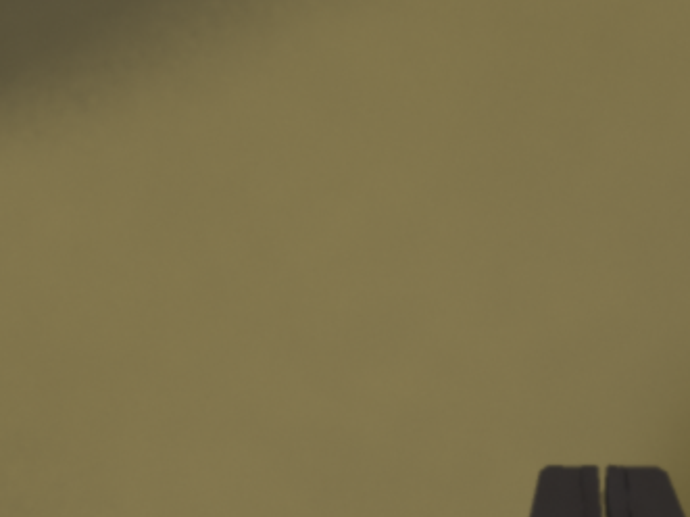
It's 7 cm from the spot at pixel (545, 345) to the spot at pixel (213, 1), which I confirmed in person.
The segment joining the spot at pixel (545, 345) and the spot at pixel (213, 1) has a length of 7 cm.
